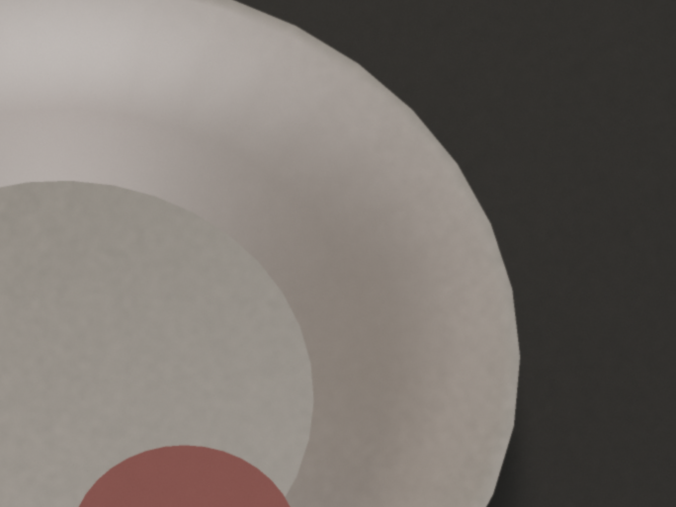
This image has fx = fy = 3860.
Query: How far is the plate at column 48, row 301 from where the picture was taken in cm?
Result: Around 72.4 centimeters.
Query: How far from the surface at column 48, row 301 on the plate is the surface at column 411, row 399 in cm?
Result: Around 7.3 centimeters.
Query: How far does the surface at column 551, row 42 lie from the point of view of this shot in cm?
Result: Around 76.8 centimeters.
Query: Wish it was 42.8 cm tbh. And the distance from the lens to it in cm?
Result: Around 76.8 centimeters.
